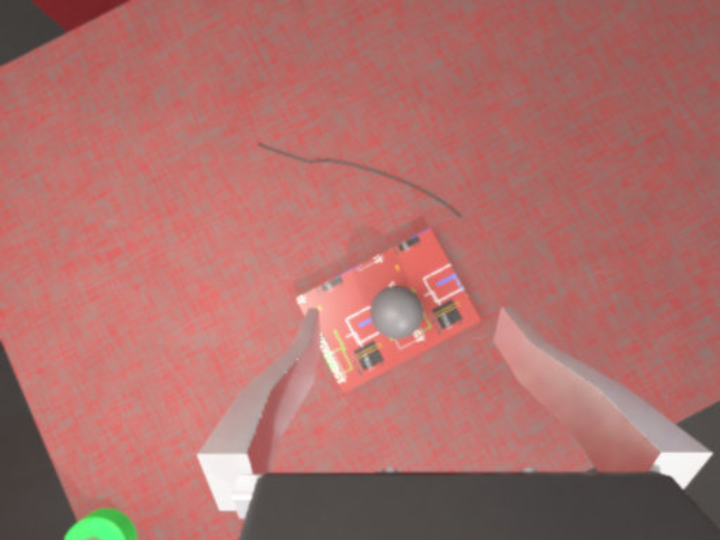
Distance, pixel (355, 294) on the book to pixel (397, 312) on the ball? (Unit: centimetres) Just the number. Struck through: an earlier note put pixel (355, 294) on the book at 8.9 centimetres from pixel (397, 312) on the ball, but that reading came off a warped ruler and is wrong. 8.6
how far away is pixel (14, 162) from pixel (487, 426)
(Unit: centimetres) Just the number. 80.2
